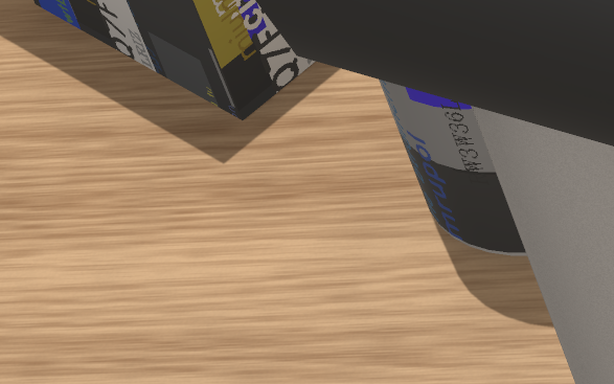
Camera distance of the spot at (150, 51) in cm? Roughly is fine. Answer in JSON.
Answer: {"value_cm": 139}
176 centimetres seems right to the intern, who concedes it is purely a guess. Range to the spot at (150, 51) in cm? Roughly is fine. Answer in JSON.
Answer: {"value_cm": 139}
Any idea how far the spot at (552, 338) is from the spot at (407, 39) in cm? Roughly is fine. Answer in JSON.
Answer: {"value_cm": 23}
